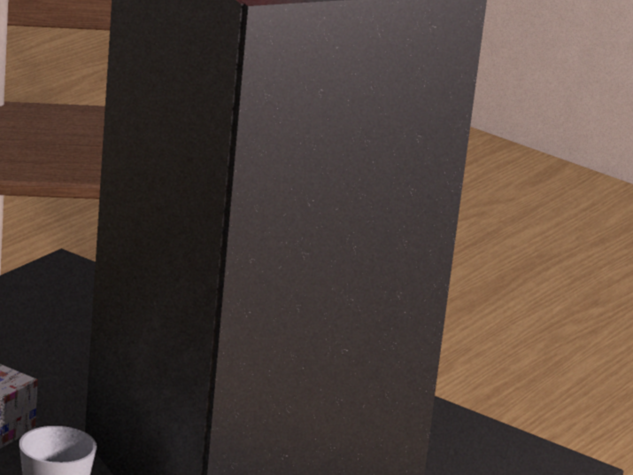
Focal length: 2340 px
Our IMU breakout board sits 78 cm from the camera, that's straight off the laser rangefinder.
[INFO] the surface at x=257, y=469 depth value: 245 cm
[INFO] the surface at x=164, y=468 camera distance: 251 cm
